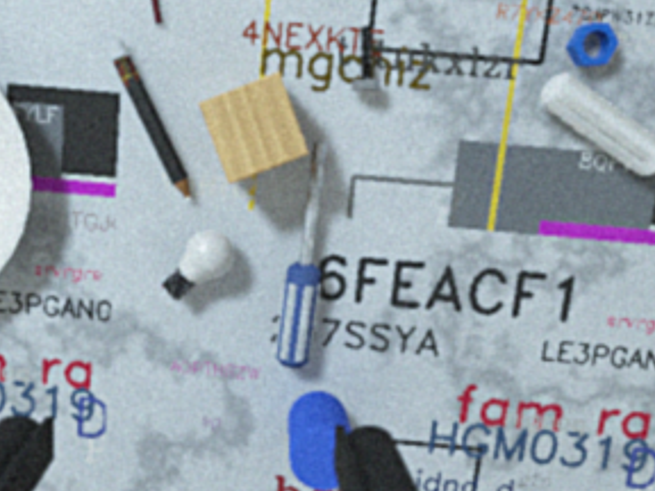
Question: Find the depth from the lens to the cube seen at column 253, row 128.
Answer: 33.4 cm

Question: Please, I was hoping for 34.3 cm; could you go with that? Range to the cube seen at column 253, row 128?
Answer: 33.4 cm

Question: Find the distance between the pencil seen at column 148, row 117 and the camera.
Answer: 36 cm

